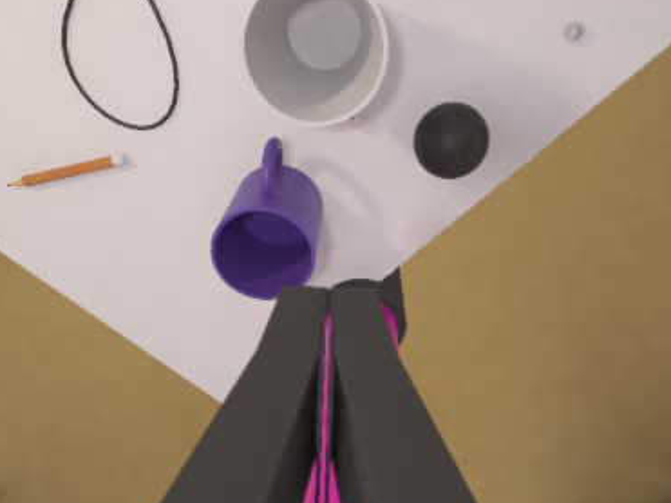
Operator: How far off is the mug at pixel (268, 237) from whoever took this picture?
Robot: Looks like 48.8 centimetres.
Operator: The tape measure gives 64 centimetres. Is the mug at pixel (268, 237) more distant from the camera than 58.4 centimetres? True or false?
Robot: True
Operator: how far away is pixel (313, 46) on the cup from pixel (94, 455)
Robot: Straight line: 218.7 centimetres.
